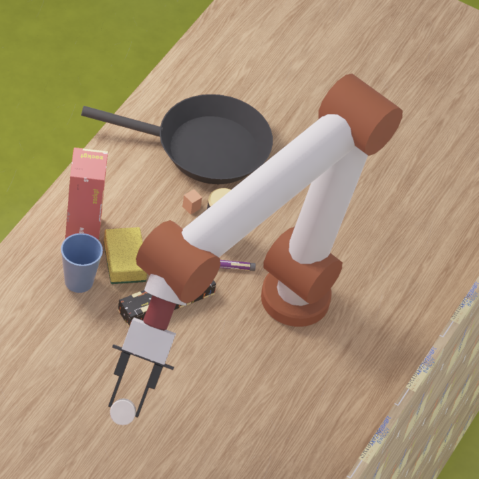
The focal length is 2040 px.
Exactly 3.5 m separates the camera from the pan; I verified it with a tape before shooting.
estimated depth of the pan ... 3.5 m
